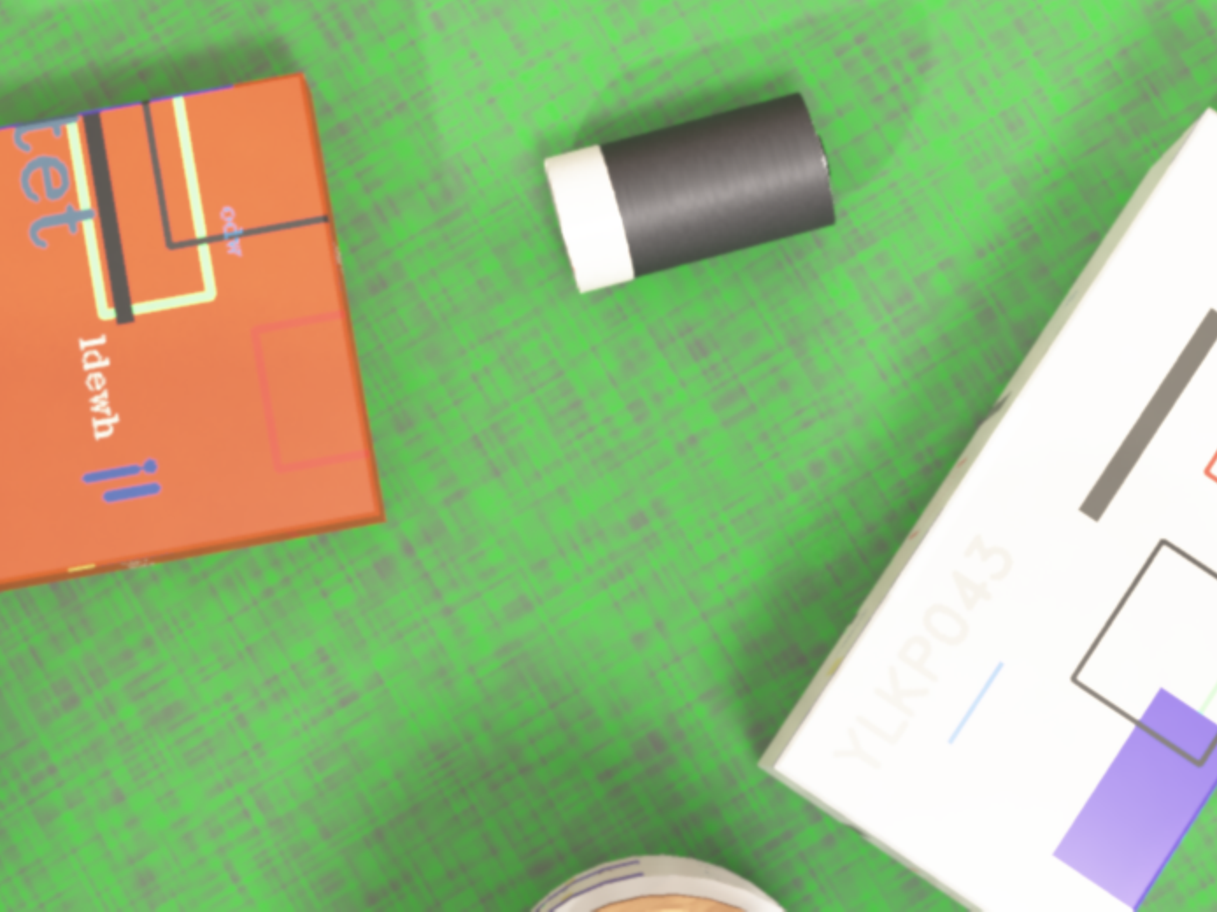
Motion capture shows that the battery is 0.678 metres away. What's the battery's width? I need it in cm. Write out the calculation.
Depth = 67.8 cm (from the question)
Opposite edges: (675, 124), (710, 256)
Size in pixels = sqrt((710 - 675)^2 + (256 - 124)^2) = 137 px
Focal length ≈ 4180 px
Actual size = depth * size in pixels / focal length = 67.8 * 137 / 4180 = 2.2 cm
